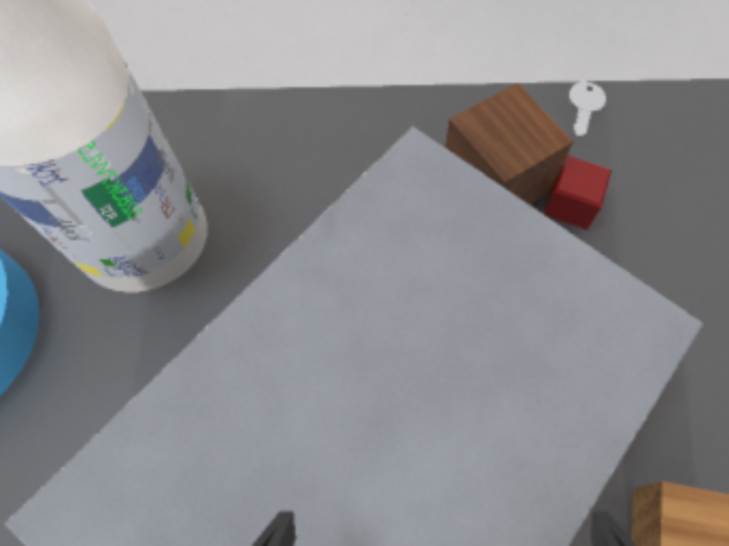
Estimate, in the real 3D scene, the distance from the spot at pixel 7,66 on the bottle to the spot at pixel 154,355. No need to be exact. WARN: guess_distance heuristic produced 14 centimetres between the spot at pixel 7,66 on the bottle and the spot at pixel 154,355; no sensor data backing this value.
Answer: As the crow flies, the spot at pixel 7,66 on the bottle to the spot at pixel 154,355 is 13 centimetres.
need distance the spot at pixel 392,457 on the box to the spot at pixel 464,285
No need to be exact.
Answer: The straight-line distance between the spot at pixel 392,457 on the box and the spot at pixel 464,285 is 6 centimetres.
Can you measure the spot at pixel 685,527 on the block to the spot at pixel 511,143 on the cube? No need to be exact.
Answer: The vector from the spot at pixel 685,527 on the block to the spot at pixel 511,143 on the cube has a length of 17 centimetres.
